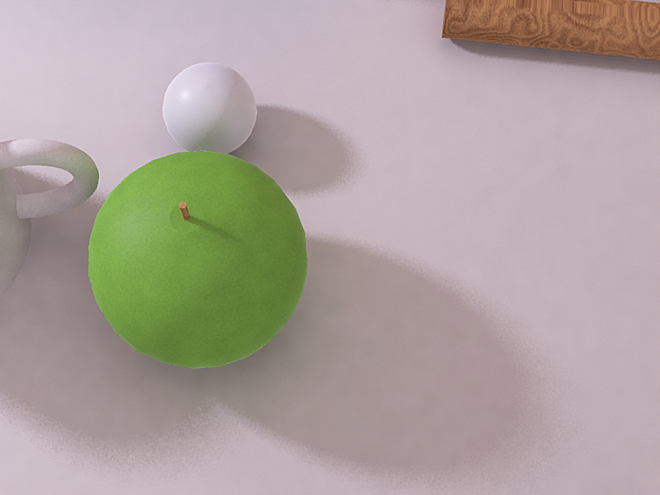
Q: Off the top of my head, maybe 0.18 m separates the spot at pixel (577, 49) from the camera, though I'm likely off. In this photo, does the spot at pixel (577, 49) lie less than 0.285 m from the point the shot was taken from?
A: no
